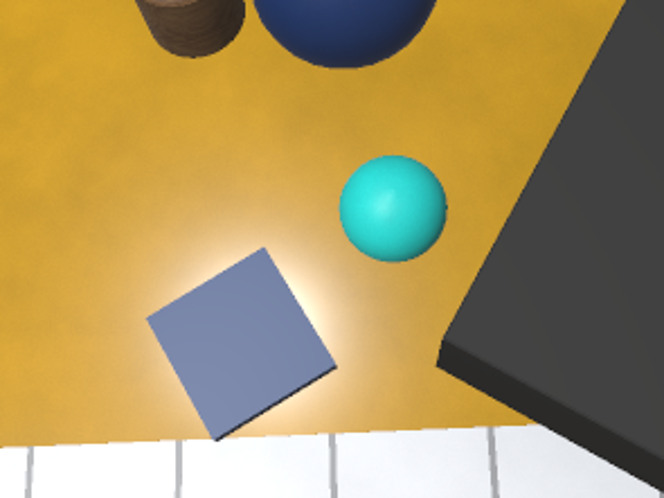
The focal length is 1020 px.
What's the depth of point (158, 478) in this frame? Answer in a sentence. The scene depth at point (158, 478) is 38.2 cm.
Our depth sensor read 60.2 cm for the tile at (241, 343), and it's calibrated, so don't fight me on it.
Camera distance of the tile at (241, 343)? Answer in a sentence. Along the camera's viewing axis, the tile at (241, 343) is 60.2 cm out.
